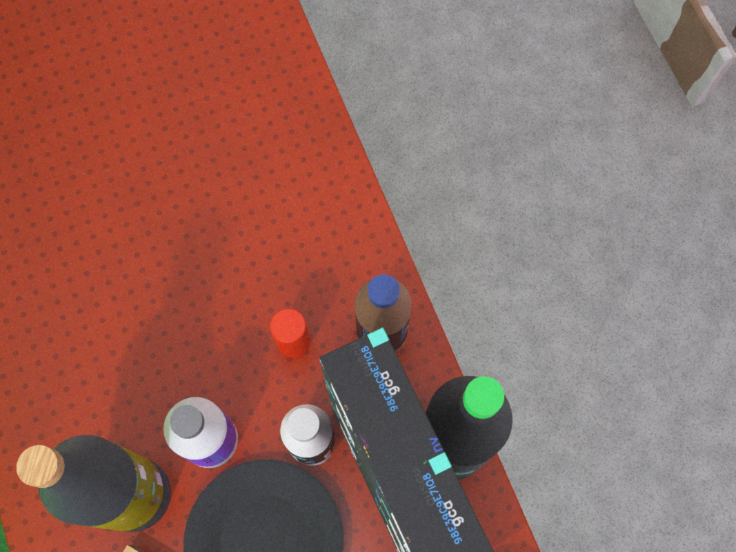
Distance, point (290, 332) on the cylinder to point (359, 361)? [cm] 23.3
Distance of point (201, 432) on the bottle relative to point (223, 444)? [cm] 4.8
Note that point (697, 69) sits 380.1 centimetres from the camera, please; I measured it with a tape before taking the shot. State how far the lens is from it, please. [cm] 380.1
